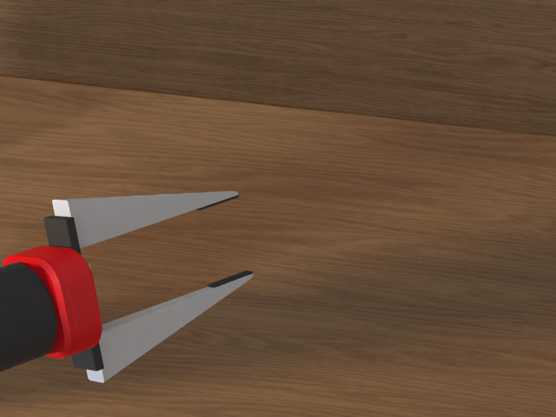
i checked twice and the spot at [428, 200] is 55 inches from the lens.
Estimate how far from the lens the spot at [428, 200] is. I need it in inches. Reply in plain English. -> The z-distance from the camera to the spot at [428, 200] is 55 inches.
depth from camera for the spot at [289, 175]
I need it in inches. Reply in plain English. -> Along the camera's viewing axis, the spot at [289, 175] is 55 inches out.
